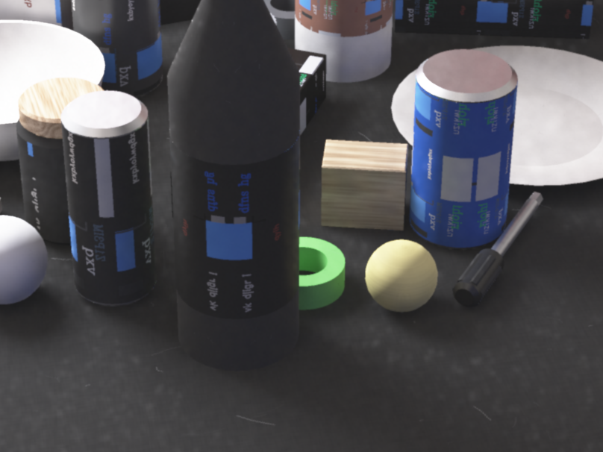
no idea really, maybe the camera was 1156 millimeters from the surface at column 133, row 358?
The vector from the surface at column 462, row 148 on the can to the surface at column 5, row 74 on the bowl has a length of 391 millimeters.
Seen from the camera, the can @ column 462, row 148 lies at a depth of 1159 millimeters.
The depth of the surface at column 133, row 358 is 1112 millimeters.
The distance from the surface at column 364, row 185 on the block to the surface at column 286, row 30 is 277 millimeters.
